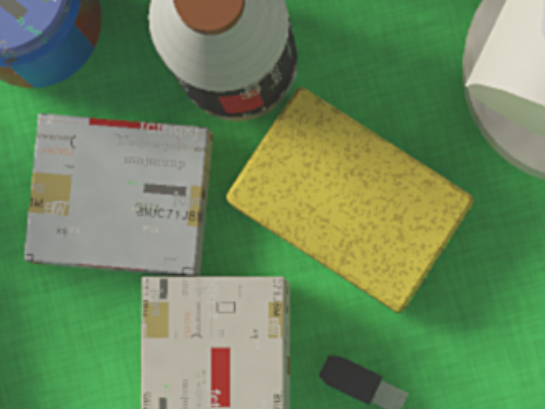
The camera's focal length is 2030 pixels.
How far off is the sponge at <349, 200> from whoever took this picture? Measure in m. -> About 0.985 m.
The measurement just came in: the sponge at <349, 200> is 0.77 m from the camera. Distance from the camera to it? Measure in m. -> 0.77 m.
